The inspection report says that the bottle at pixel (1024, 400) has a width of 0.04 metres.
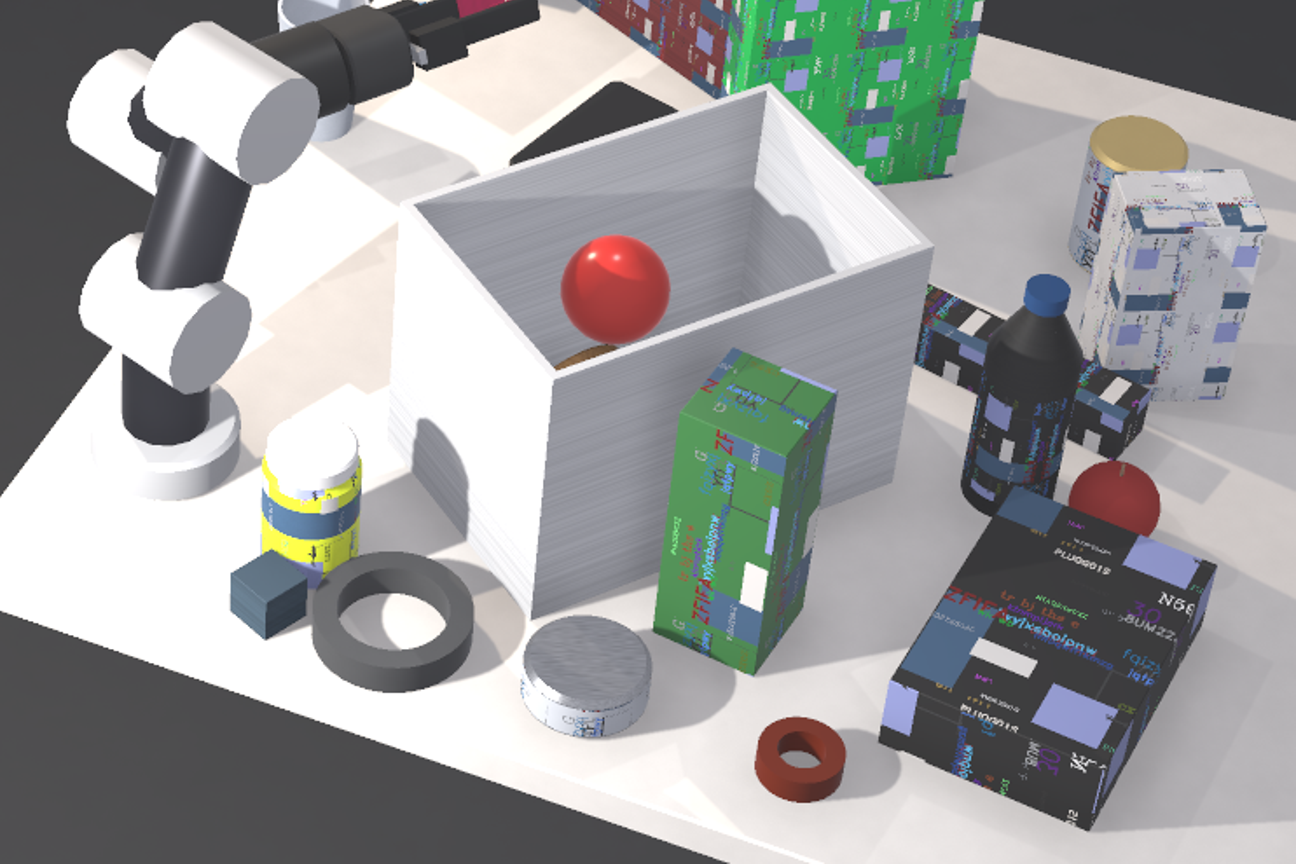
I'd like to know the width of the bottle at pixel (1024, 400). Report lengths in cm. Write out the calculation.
Physical span: about 4.0 cm (given)
No estimate is needed, so the answer is 4.0 cm.
